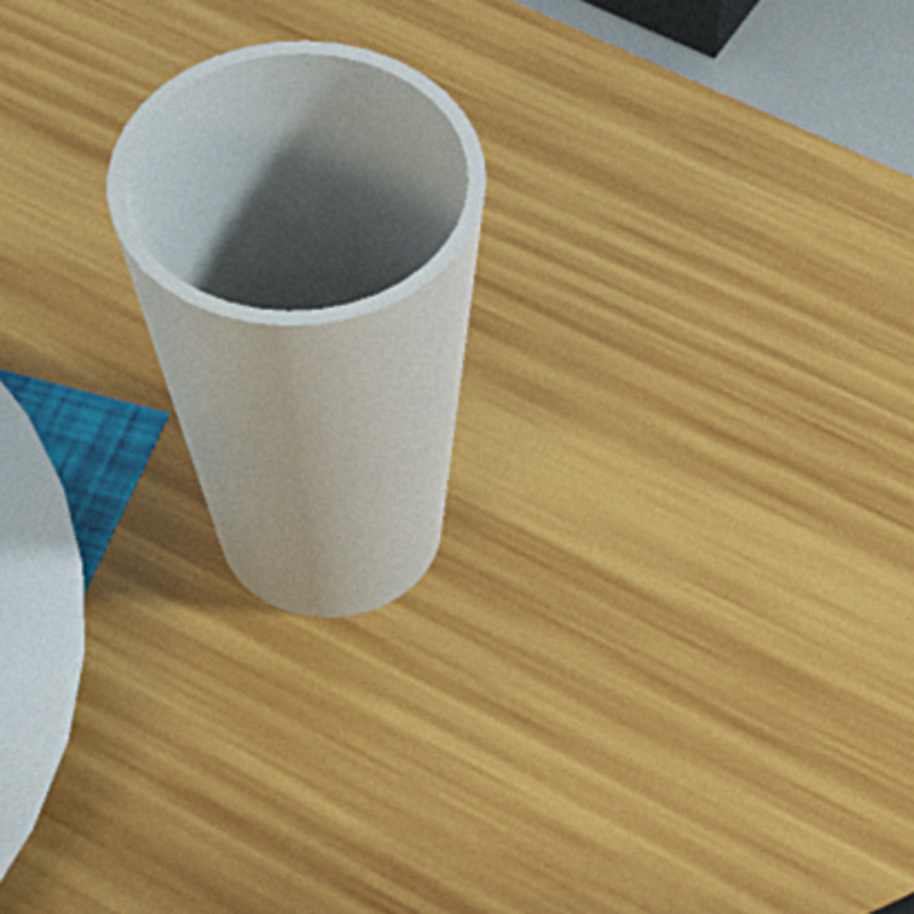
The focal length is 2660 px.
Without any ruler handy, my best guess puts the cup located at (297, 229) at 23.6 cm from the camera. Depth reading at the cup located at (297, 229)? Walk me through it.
Actual size ≈ 6.0 cm
Endpoints: (164, 376), (473, 273)
Size in the image = √((473 - 164)² + (376 - 273)²) = 326 px
Depth = focal length × actual size / size in the image = 2660 × 6.0 / 326 = 49.0 cm
